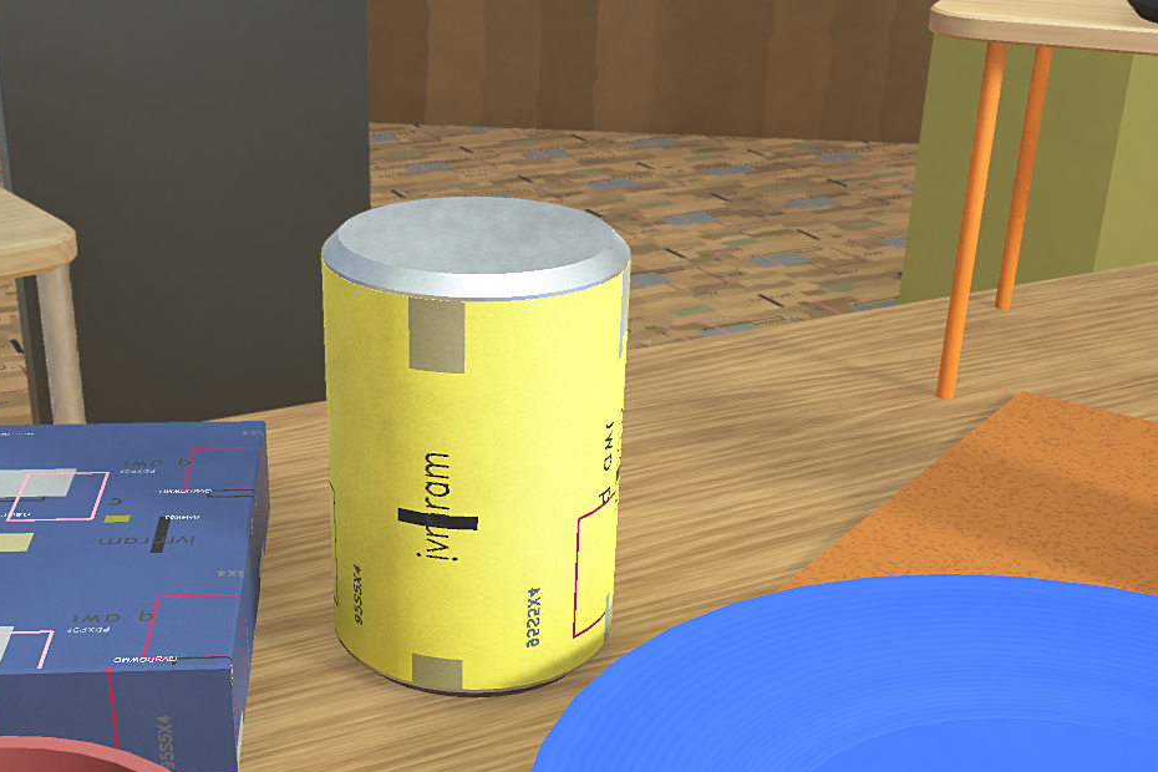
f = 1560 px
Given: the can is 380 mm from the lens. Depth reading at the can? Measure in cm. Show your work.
Distance = 38.0 cm (your figure)
There's nothing to calculate: the depth is 38.0 cm.
